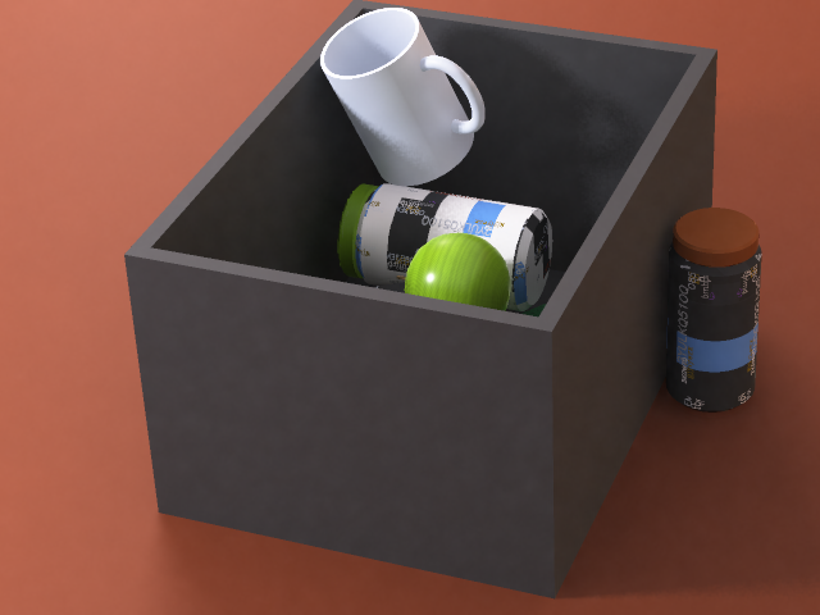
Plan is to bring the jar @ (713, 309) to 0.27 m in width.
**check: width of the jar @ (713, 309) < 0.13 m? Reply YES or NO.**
YES

